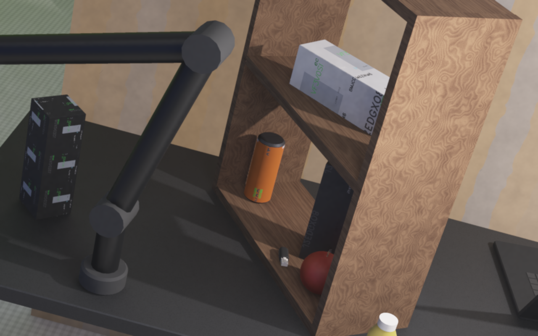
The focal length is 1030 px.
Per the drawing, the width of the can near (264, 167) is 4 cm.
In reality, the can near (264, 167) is 4 cm wide.
